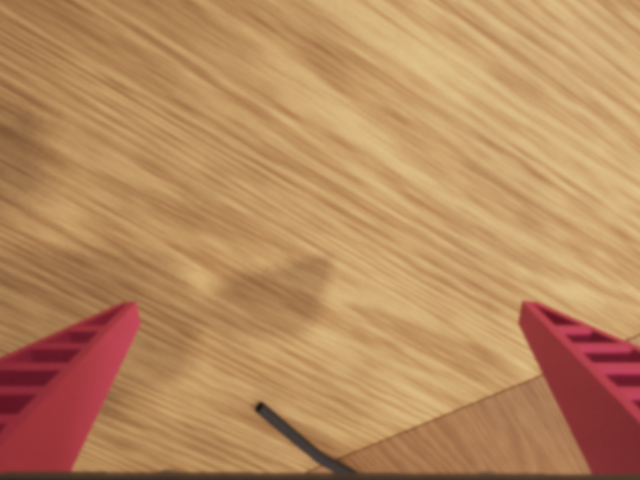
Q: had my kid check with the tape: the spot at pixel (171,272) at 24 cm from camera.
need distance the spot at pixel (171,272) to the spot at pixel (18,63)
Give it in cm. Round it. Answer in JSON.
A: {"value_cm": 11}
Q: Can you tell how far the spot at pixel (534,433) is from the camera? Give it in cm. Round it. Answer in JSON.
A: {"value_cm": 28}
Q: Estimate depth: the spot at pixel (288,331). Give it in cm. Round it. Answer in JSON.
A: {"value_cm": 25}
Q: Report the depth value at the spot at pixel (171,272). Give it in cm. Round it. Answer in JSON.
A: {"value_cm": 24}
